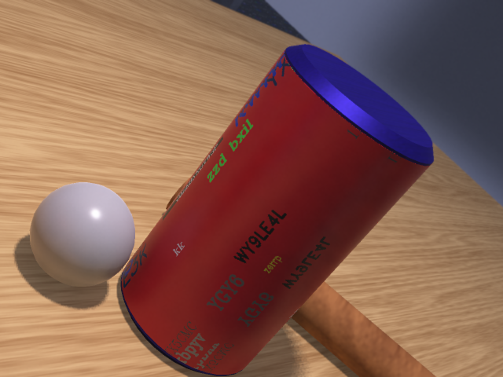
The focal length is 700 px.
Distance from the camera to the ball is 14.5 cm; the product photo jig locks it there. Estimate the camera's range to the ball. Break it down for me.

Depth ≈ 14.5 cm (from the question)
So the depth is 14.5 cm.
